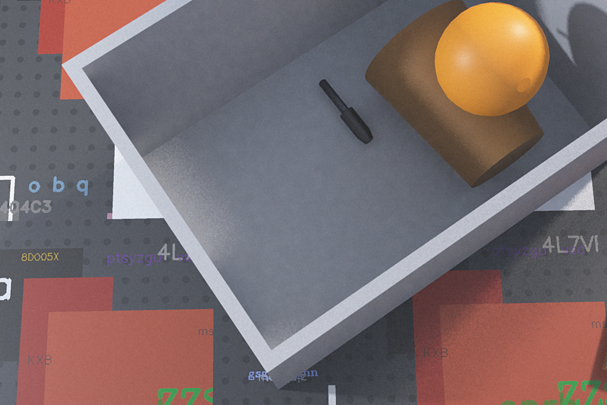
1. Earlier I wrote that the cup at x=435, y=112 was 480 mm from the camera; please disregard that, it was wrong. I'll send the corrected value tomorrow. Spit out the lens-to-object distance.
584 mm
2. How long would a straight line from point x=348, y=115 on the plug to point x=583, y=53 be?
165 mm
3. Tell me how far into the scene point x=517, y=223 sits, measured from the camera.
636 mm
